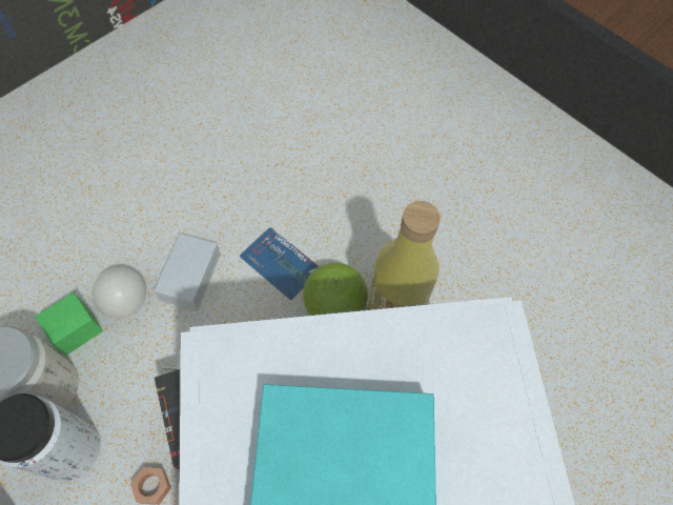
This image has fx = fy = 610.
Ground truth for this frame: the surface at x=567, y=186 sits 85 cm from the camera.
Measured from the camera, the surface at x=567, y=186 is 85 cm away.
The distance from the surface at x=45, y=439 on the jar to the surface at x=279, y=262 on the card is 34 cm.
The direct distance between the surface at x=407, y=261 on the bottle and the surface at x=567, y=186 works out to 39 cm.
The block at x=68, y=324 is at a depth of 70 cm.
